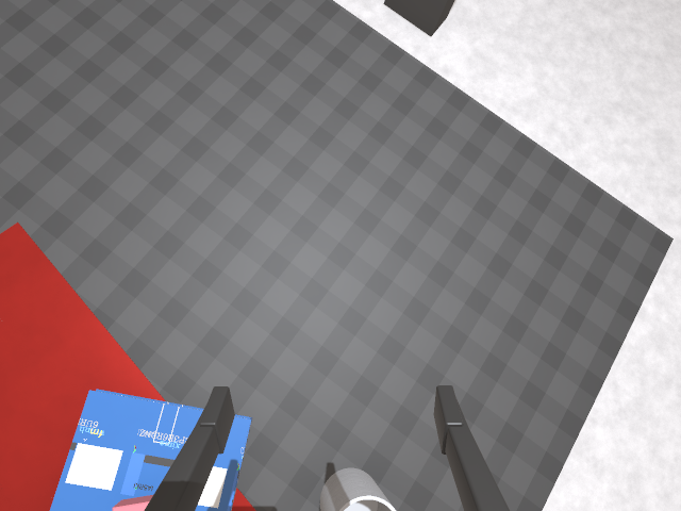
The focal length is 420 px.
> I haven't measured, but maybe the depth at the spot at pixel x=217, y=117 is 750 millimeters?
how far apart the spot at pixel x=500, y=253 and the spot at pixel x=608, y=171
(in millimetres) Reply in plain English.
Close to 1460 millimeters.
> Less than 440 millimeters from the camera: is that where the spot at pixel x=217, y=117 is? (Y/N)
N
